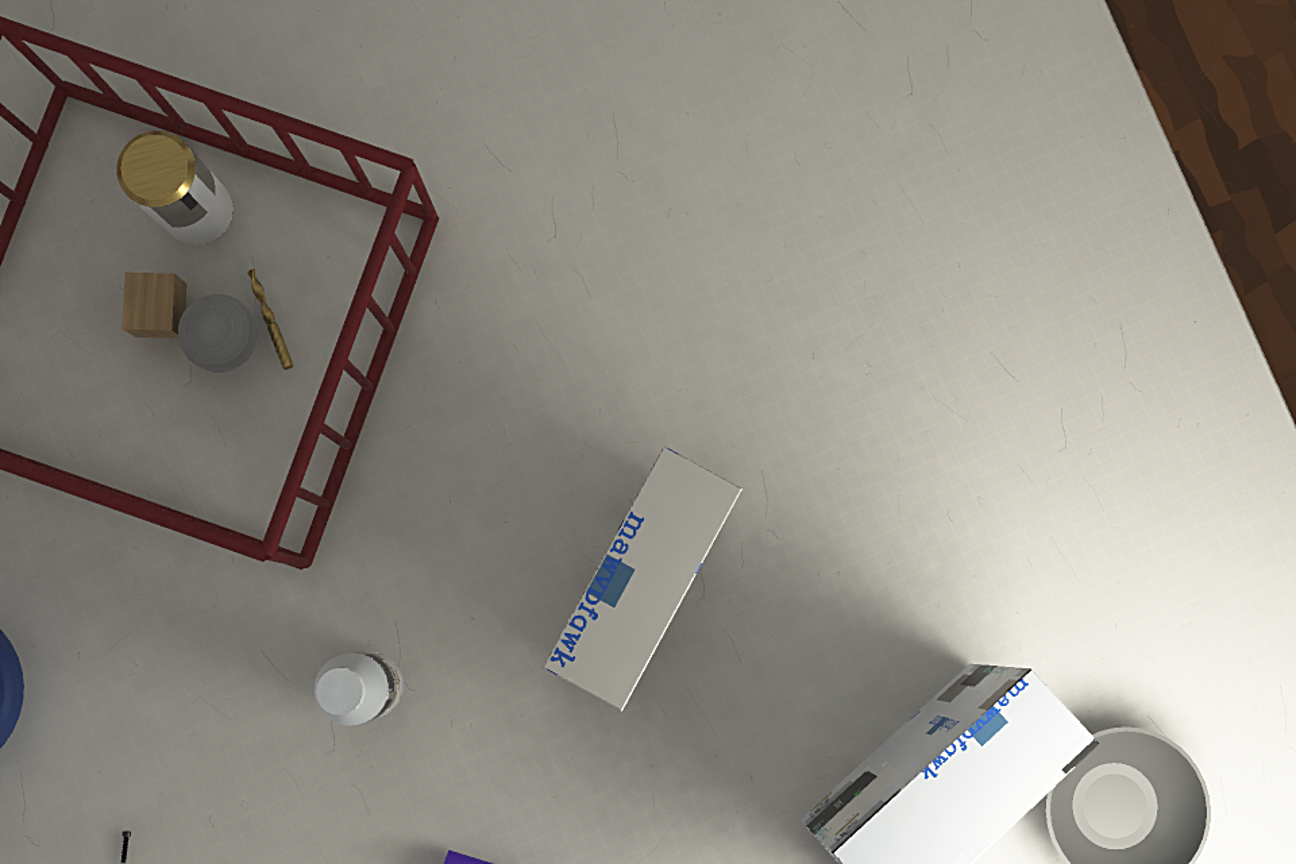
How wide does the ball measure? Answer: Around 0.055 m, I'd say.
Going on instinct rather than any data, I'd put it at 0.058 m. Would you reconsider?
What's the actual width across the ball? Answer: Somewhere near 0.055 m.
